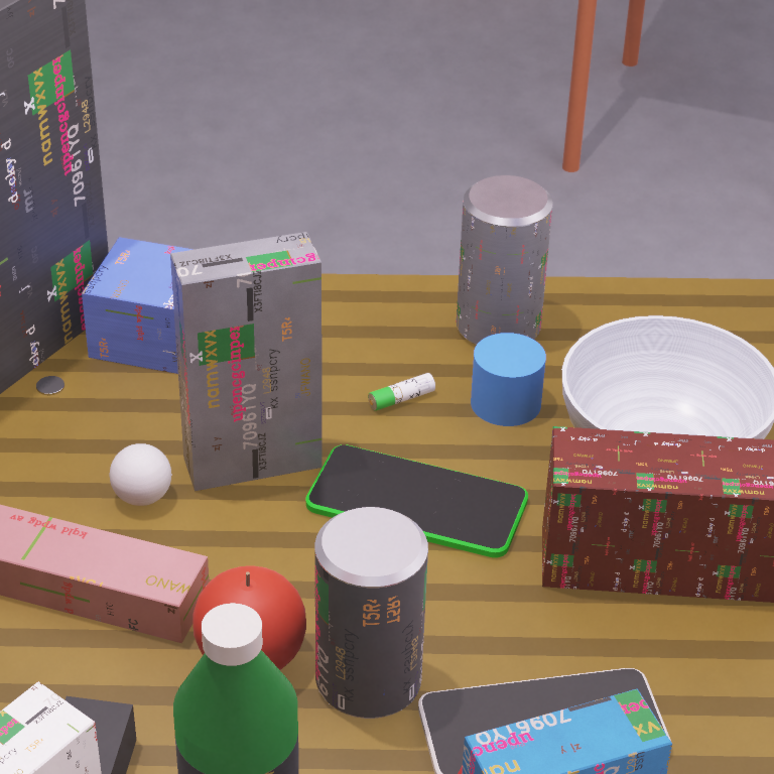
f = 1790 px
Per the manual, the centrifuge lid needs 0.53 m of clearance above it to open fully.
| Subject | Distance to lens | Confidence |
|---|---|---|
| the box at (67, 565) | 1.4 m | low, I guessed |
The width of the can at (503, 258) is 0.065 m.
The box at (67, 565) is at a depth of 1.147 m.
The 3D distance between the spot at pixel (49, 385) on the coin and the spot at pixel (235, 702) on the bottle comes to 0.503 m.
